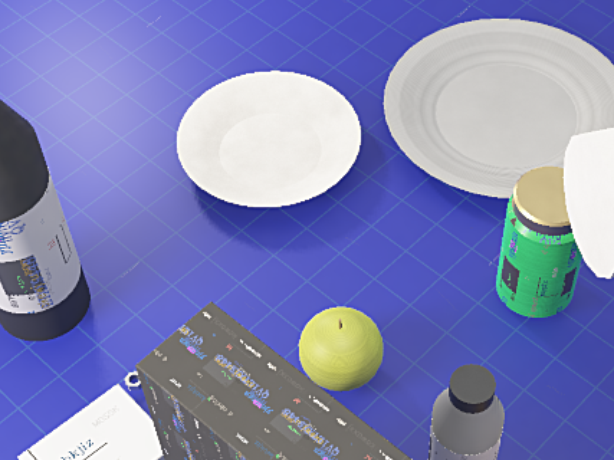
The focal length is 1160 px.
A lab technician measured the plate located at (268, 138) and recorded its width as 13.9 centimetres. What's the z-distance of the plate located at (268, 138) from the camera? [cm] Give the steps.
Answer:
Actual size ≈ 13.9 cm (from the question)
Edges: (177, 139), (360, 139)
Size in pixels = 360 − 177 = 183 px
Distance from the camera = focal length × actual size ÷ size in pixels = 1160 × 13.9 ÷ 183 = 88.1 cm
